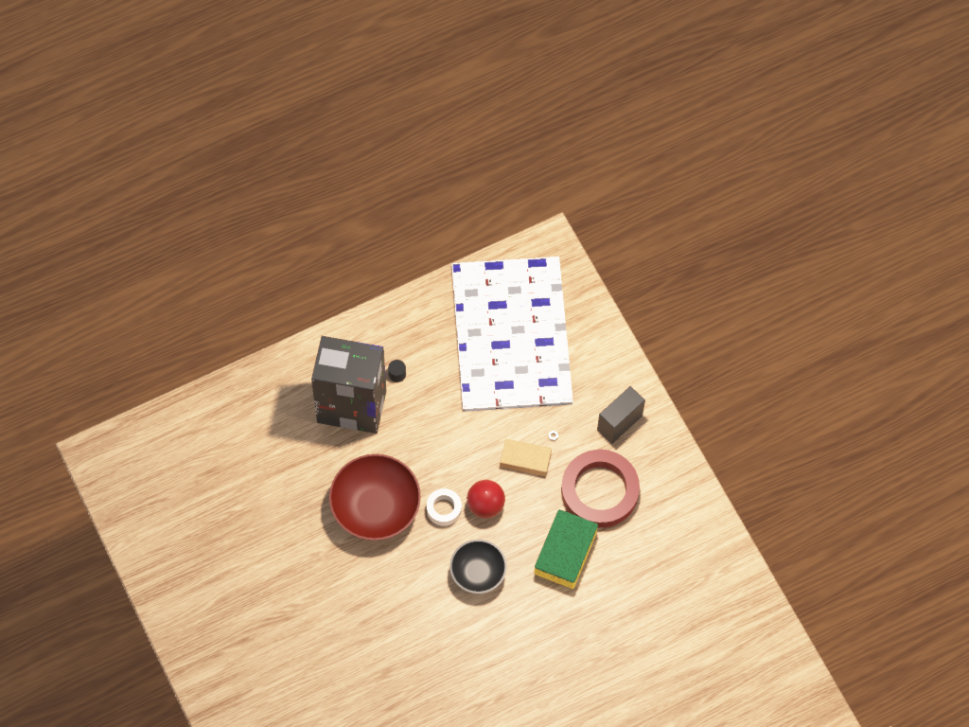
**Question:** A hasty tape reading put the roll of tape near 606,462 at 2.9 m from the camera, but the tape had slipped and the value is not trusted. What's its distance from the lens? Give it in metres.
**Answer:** around 3.86 m

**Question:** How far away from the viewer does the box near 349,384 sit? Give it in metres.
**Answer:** around 3.74 m

